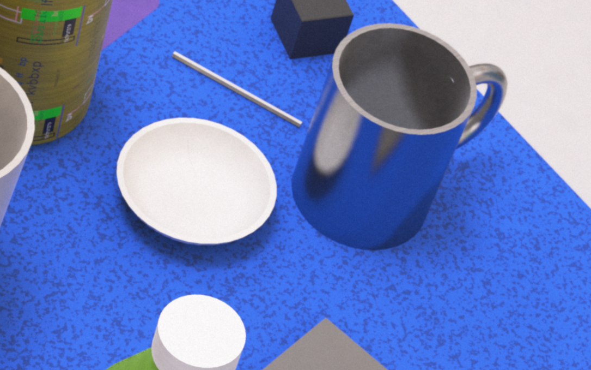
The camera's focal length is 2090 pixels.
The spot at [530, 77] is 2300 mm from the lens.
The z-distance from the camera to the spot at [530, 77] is 2300 mm.
